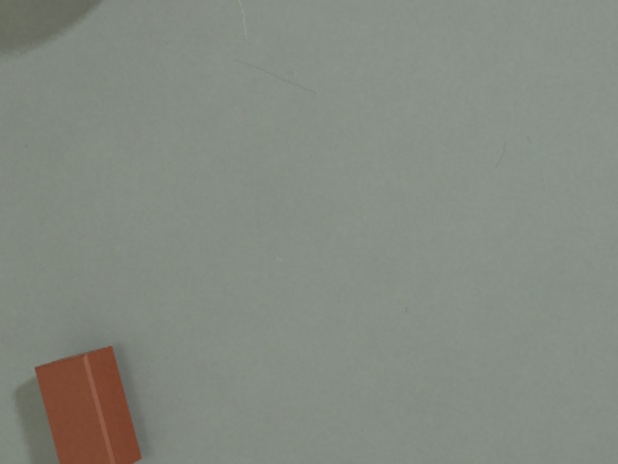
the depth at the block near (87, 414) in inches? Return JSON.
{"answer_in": 14.1}
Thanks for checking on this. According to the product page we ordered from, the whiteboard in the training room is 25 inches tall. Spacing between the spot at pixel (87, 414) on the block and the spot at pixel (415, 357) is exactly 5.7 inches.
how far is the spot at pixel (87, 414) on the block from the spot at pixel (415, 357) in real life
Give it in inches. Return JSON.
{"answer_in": 5.7}
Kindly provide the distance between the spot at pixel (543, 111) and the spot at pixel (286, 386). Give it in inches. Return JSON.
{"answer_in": 5.9}
